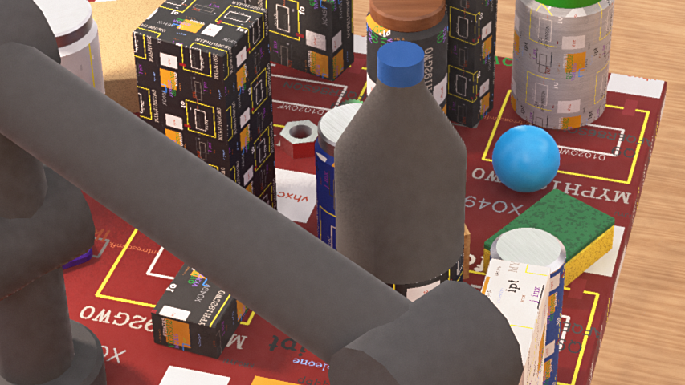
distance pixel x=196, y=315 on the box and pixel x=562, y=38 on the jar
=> 40.8cm
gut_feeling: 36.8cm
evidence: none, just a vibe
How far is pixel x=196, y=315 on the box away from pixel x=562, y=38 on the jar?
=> 40.8cm
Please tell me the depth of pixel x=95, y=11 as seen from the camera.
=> 171.3cm
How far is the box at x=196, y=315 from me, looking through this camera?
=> 138.5cm
